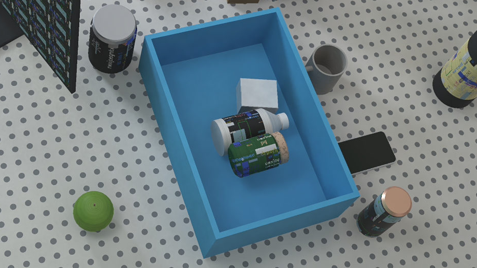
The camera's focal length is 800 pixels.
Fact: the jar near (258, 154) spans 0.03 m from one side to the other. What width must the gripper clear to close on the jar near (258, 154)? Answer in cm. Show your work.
True span ≈ 3.0 cm, as given
Answer: 3.0 cm
